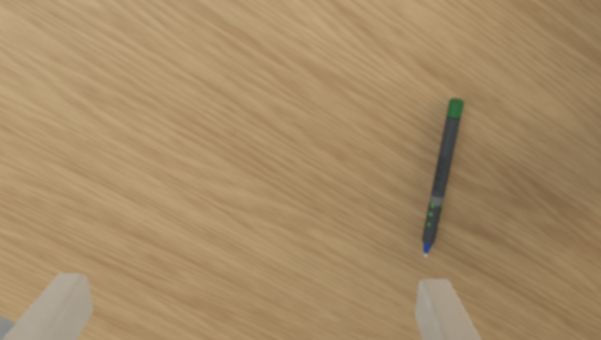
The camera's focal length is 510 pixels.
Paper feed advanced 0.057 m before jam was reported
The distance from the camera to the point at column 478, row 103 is 0.293 m.
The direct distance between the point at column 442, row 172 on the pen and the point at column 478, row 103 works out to 0.045 m.
